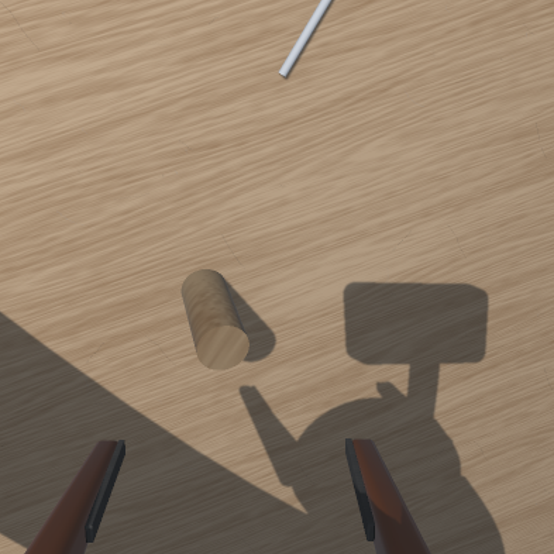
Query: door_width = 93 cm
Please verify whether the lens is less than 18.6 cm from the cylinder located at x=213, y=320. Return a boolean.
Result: false
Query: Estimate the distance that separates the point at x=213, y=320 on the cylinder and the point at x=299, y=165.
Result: 8.7 cm
